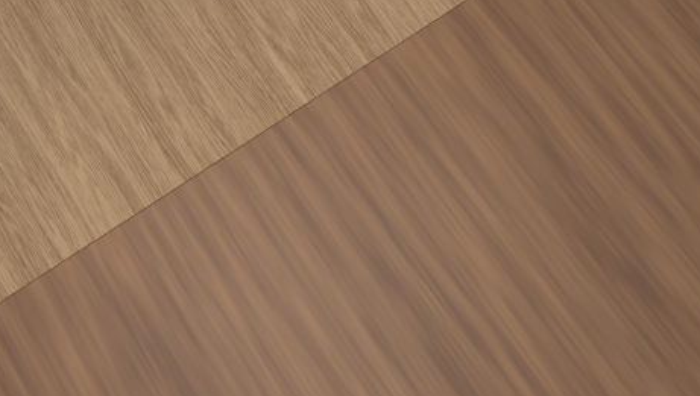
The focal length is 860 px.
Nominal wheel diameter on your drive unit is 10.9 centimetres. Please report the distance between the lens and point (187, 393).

It's about 39.2 centimetres away.

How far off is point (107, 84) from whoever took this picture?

That's 127.6 centimetres.

